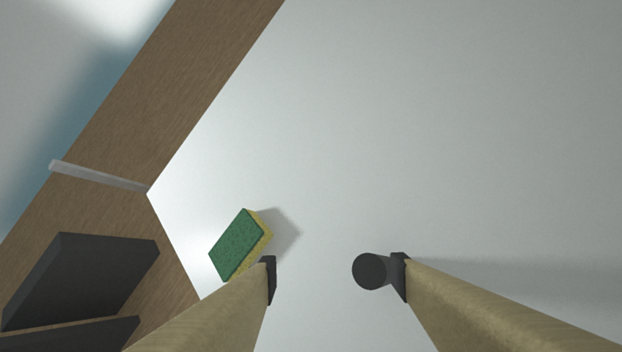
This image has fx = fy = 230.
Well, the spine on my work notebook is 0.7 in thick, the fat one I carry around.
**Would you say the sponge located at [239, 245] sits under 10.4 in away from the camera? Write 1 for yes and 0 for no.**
0

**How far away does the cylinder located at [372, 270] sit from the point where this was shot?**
7.9 in

